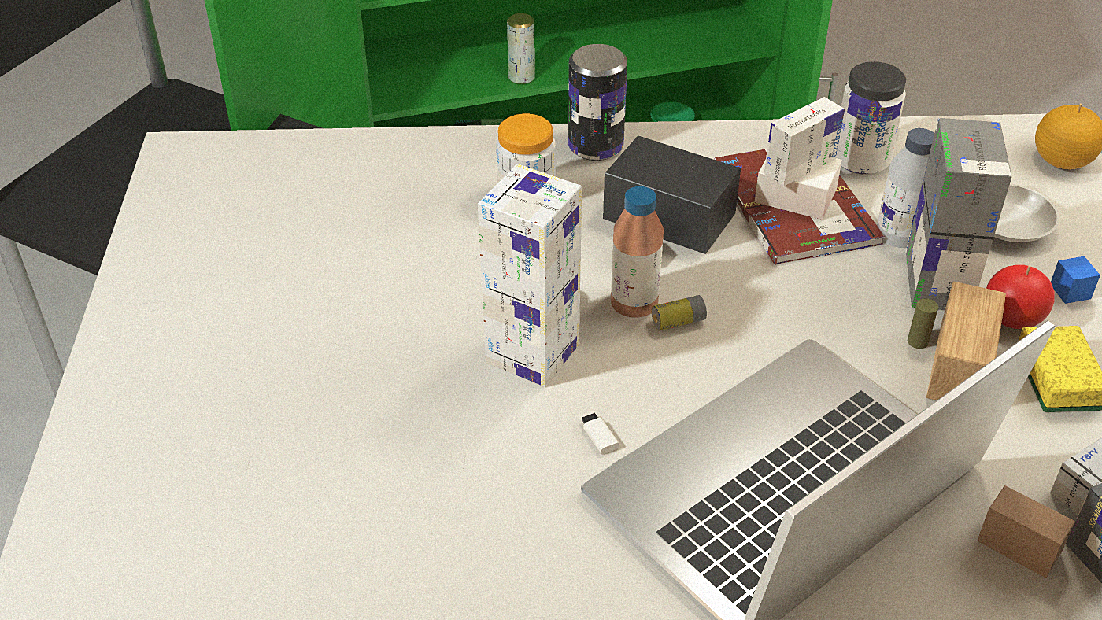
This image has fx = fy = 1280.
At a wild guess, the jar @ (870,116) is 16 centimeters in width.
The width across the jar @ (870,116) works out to 6.1 centimeters.
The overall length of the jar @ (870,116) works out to 12.7 centimeters.
